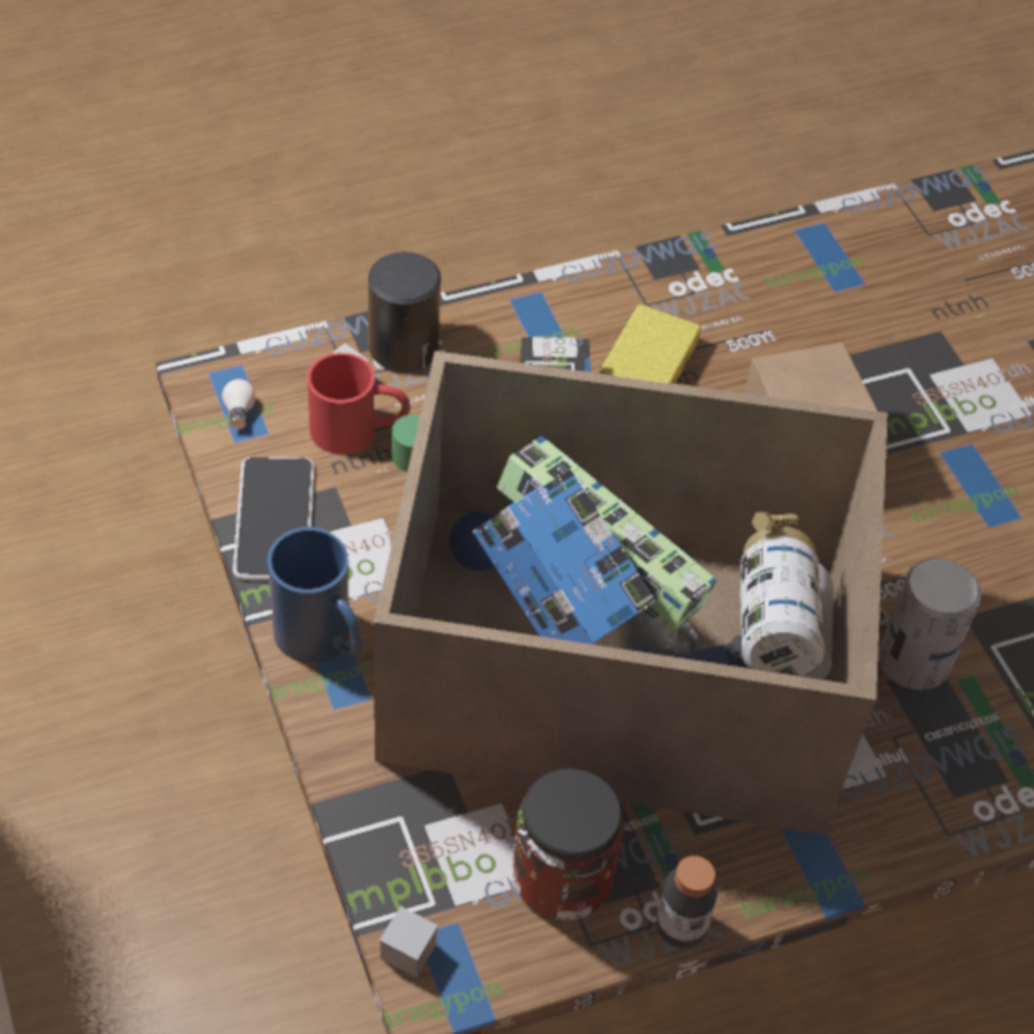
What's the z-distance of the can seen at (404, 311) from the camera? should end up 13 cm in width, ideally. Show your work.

Physical size ≈ 7.2 cm
Endpoints: (368, 311), (440, 311)
Size in the image = 440 − 368 = 72 px
Focal length ≈ 1980 px
Distance = focal length × physical size / size in the image = 1980 × 7.2 / 72 = 198.0 cm
